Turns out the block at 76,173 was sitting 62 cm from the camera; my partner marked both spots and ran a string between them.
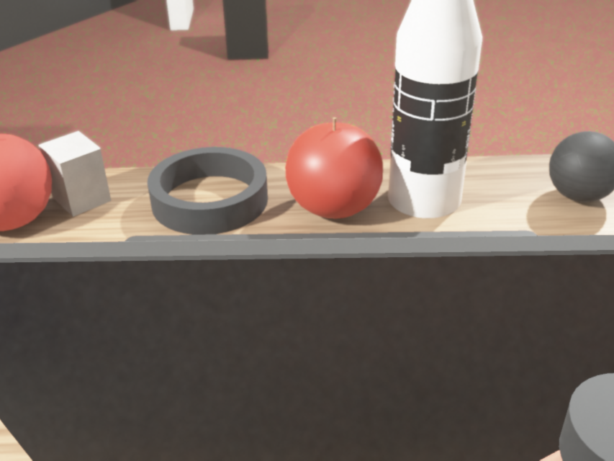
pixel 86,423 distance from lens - 36 cm
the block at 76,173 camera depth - 62 cm
